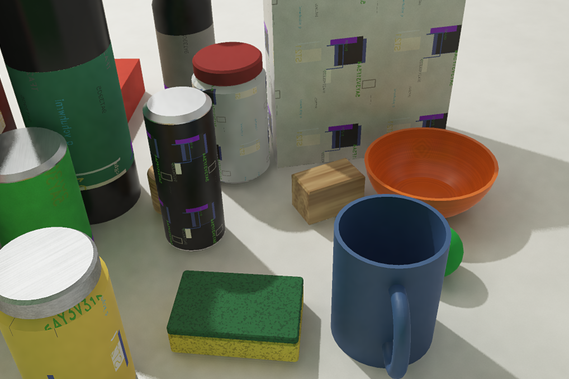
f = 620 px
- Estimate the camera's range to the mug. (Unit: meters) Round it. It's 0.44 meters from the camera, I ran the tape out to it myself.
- 0.44 meters
